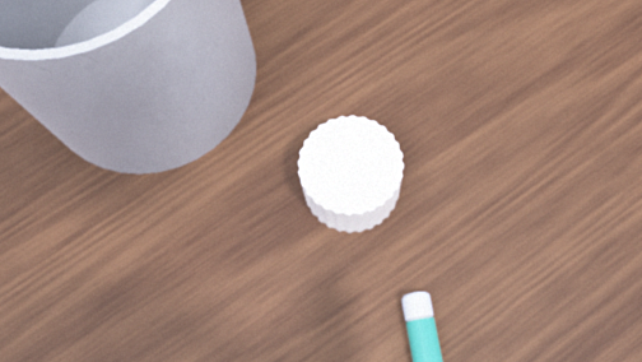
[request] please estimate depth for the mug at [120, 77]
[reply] approx. 0.198m
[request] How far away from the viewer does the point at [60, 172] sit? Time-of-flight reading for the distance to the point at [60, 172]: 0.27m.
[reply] 0.27m
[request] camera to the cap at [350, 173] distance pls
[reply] approx. 0.236m
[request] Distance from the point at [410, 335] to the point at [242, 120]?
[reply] approx. 0.11m
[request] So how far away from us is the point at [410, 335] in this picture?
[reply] approx. 0.233m
